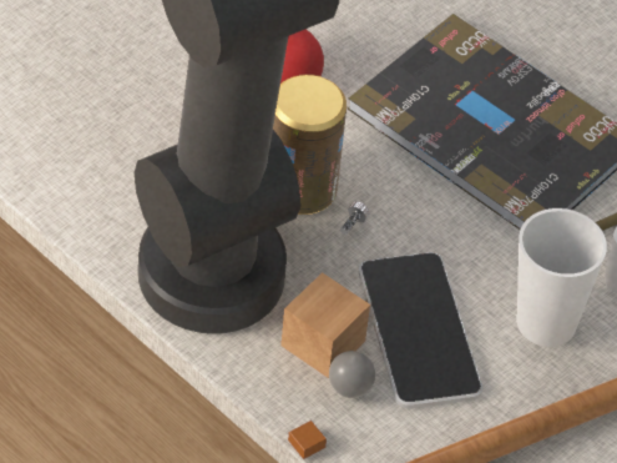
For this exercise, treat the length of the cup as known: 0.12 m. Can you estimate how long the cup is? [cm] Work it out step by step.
Physical span = 12.0 cm (from the question)
So the length is 12.0 cm.
